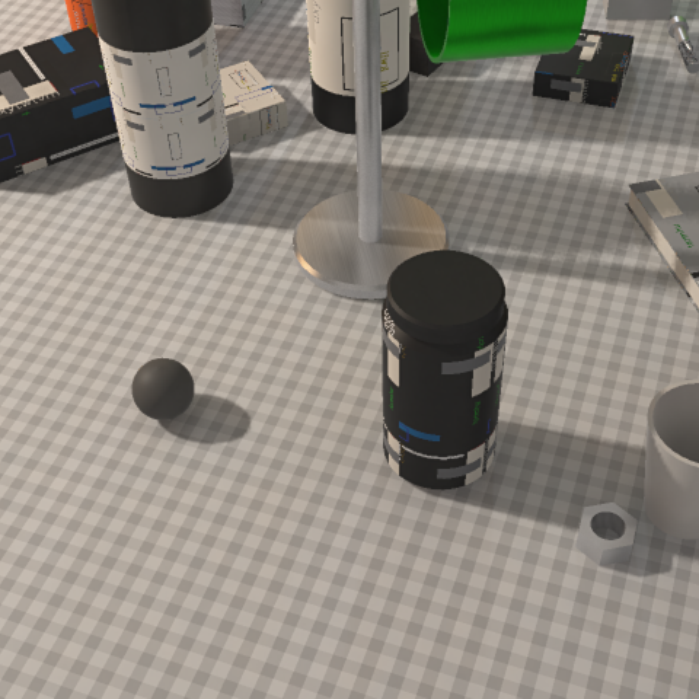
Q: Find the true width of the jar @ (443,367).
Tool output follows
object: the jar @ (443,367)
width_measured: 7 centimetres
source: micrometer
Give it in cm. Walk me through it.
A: Real size = 7.0 cm (your figure)
There's nothing to calculate: the width is 7.0 cm.
